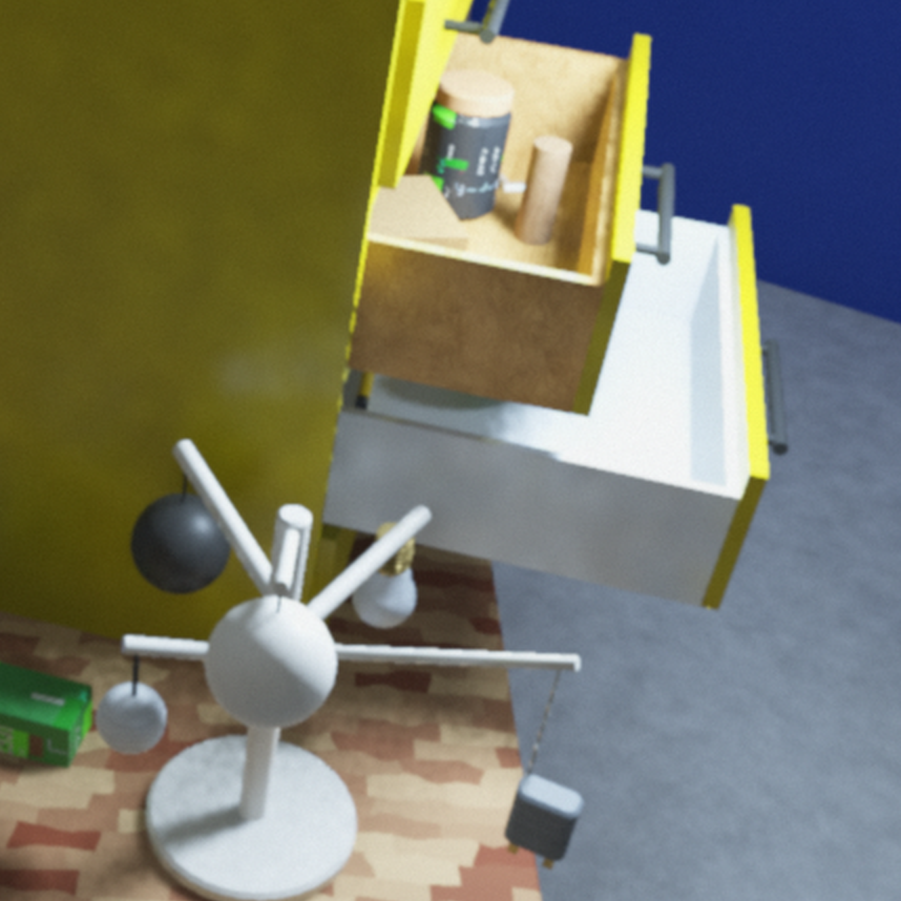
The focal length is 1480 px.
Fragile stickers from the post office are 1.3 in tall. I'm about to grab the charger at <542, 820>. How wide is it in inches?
about 1.4 in
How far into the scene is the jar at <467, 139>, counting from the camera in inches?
about 43 in
